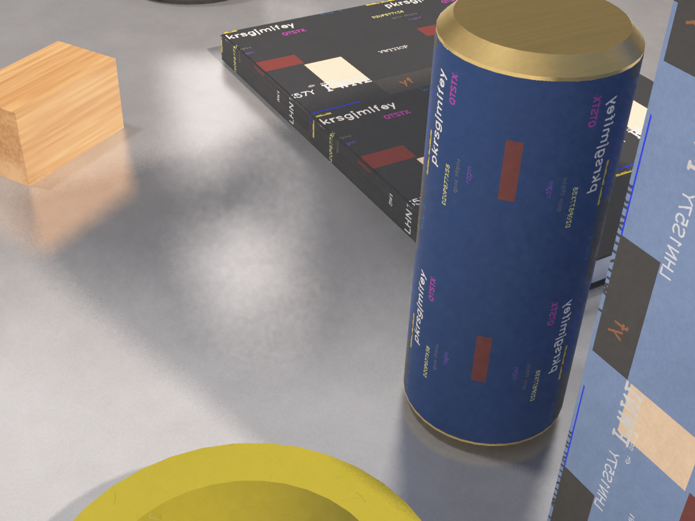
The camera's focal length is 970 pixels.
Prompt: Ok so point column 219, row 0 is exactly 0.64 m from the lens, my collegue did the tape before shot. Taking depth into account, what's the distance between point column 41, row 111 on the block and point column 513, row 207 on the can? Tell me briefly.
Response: Straight line: 0.26 m.

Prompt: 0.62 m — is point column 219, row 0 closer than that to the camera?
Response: No

